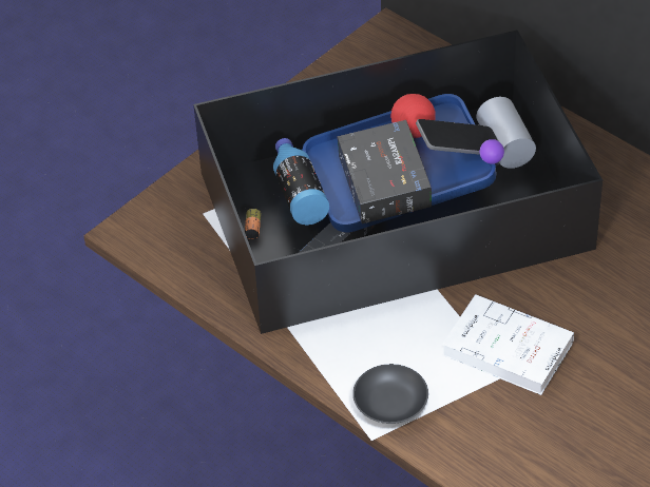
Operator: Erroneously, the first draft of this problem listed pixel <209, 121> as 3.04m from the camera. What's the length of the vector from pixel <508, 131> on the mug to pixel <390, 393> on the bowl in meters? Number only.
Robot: 0.56
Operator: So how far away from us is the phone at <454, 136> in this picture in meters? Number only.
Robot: 3.42
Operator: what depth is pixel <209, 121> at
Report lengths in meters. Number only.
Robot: 3.47
